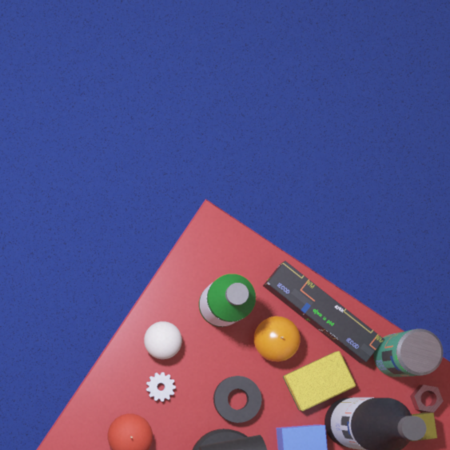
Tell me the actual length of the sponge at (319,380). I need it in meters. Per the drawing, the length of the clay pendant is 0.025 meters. It measures roughly 0.09 meters.
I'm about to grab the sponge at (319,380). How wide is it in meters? Around 0.06 meters across.
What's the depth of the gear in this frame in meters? 1.54 meters from the camera.
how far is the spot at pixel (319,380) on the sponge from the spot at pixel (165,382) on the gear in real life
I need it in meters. Around 0.23 meters, point to point.
